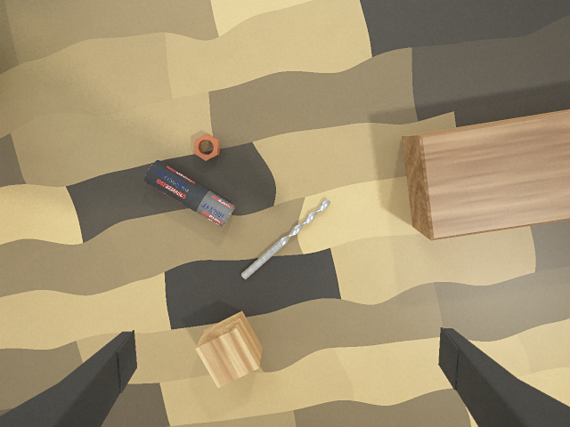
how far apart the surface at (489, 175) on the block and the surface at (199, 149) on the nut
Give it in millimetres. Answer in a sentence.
A straight line from the surface at (489, 175) on the block to the surface at (199, 149) on the nut would be 150 mm long.
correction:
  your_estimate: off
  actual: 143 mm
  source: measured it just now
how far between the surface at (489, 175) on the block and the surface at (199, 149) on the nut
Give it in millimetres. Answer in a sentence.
A string stretched from the surface at (489, 175) on the block to the surface at (199, 149) on the nut would measure 143 mm.
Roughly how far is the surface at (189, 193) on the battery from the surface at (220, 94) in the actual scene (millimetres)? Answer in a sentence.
The vector from the surface at (189, 193) on the battery to the surface at (220, 94) has a length of 55 mm.
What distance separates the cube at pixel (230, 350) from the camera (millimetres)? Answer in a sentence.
The camera is separated from the cube at pixel (230, 350) by 240 mm.
